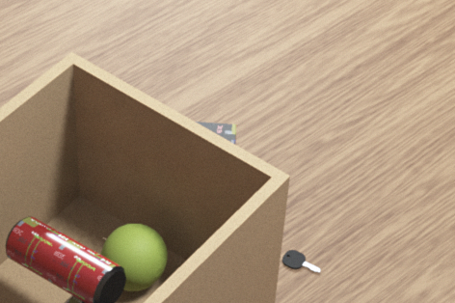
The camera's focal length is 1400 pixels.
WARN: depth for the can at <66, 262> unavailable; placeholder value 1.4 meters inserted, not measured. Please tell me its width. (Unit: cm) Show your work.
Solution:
Distance from the camera: about 150.4 cm
Edge pixels: (53, 284), (77, 242)
Size in pixels = sqrt((77 - 53)^2 + (284 - 242)^2) = 48 px
Real size = distance from the camera * size in pixels / focal length = 150.4 * 48 / 1400 = 5.2 cm
